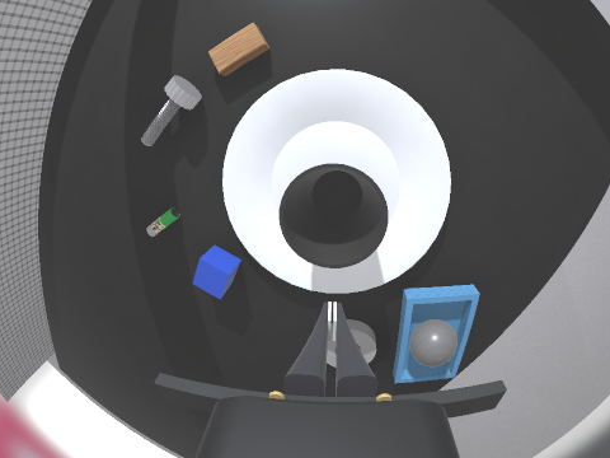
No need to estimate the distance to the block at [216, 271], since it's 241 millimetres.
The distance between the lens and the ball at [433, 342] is 220 millimetres.
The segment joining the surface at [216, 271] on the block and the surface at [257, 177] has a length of 92 millimetres.
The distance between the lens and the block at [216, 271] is 241 millimetres.
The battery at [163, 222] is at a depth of 255 millimetres.
